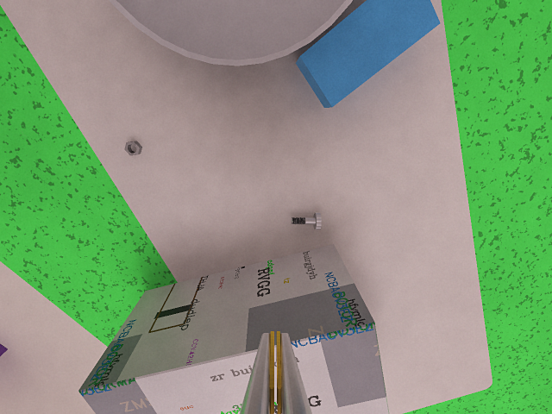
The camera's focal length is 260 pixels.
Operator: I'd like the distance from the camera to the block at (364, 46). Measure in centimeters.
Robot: approx. 15.5 cm
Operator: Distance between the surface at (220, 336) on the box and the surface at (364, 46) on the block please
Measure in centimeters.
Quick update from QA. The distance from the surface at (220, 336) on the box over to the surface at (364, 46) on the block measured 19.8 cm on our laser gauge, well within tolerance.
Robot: 19.8 cm
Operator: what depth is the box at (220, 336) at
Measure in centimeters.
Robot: approx. 16.1 cm
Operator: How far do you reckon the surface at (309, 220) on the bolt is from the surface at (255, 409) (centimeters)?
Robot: approx. 14.3 cm
